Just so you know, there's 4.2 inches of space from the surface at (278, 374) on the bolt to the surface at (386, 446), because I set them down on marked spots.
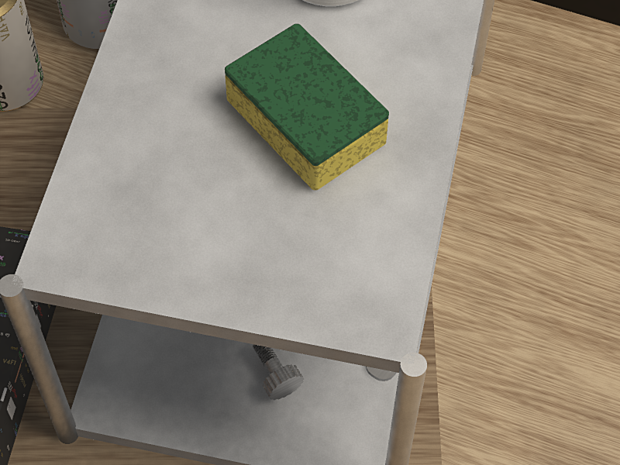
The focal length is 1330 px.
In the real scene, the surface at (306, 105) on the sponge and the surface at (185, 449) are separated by 13 inches, point to point.
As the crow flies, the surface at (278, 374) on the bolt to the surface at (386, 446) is 4.2 inches.
